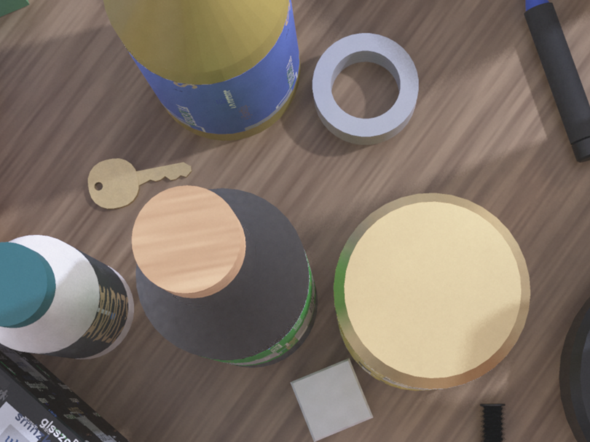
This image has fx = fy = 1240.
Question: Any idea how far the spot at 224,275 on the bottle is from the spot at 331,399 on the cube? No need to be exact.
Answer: 21 cm

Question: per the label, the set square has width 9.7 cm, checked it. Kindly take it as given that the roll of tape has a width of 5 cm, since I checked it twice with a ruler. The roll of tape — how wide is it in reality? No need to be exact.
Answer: 5 cm

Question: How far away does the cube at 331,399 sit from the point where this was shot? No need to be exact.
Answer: 56 cm

